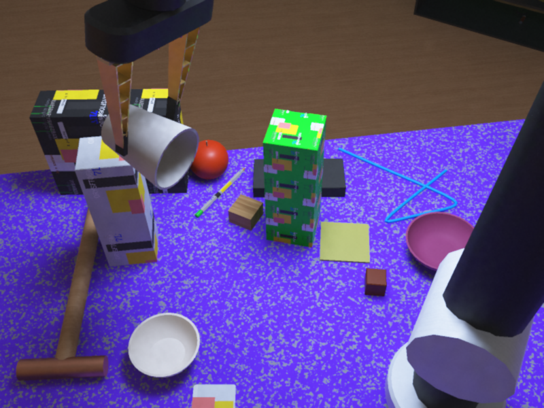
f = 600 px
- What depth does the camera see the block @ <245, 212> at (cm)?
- 93 centimeters
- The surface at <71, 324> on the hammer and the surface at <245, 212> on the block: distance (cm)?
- 30 centimeters
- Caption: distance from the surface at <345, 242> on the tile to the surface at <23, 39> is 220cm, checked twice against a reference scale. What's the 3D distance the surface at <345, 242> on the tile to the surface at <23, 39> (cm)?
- 220 centimeters
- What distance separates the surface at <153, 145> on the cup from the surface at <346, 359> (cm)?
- 39 centimeters
